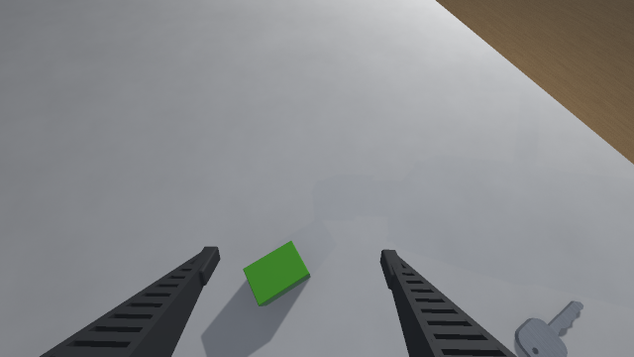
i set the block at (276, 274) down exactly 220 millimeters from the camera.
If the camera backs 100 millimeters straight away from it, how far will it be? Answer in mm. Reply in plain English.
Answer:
Going by the figure you gave, it's 320 millimeters.
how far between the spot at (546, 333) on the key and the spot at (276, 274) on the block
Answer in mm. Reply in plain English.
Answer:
259 millimeters
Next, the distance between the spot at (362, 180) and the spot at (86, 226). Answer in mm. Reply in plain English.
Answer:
Straight line: 334 millimeters.
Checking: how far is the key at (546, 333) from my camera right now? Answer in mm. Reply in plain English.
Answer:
222 millimeters from the camera.
